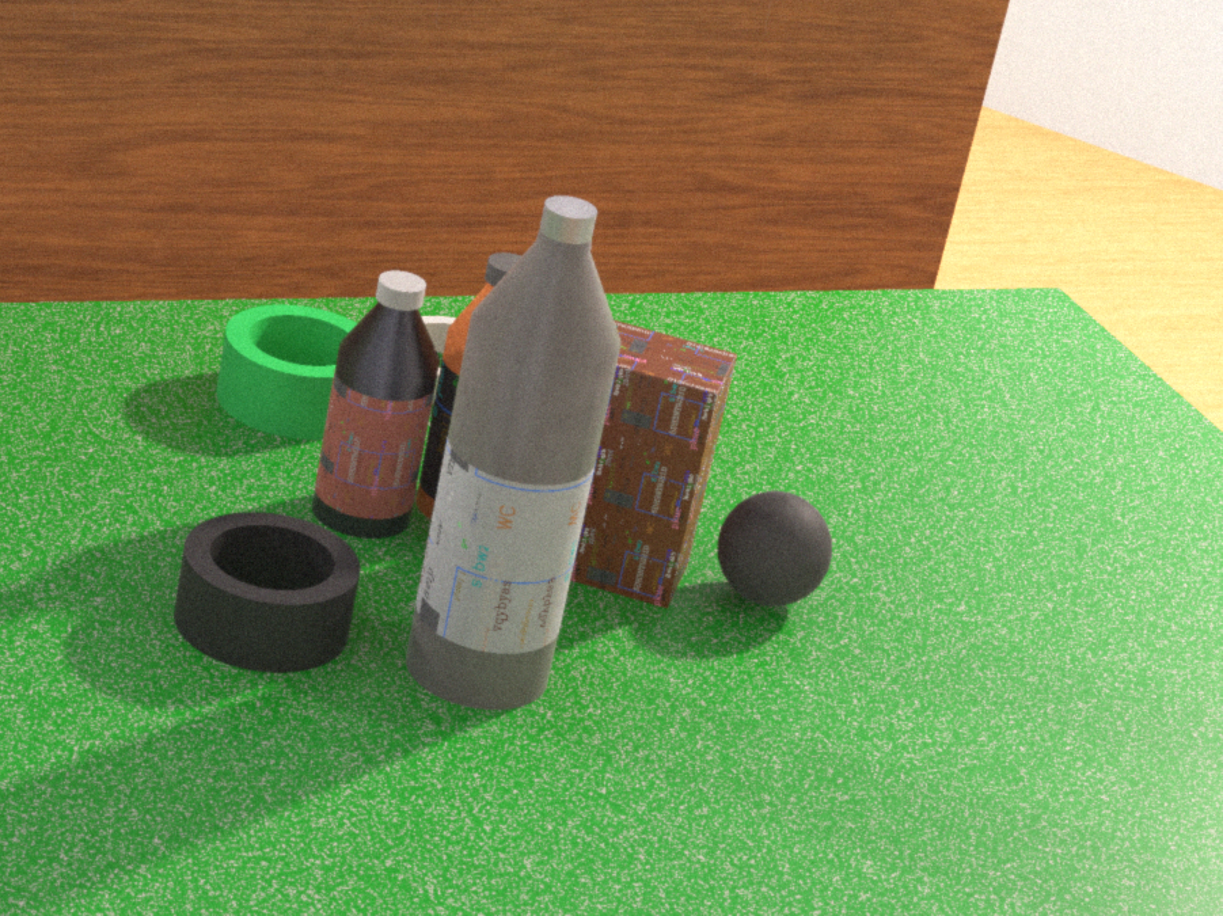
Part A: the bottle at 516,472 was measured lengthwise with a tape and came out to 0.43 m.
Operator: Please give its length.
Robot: 0.43 m.
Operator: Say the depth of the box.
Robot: 2.69 m.
